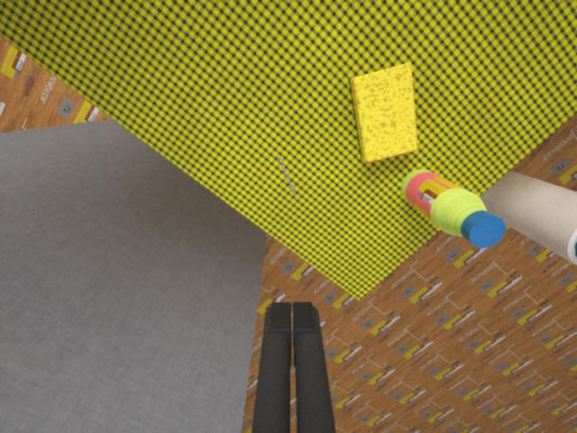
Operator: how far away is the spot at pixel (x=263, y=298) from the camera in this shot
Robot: 137.8 centimetres
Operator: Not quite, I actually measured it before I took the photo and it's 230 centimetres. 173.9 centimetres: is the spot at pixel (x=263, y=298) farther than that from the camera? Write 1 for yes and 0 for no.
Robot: 1
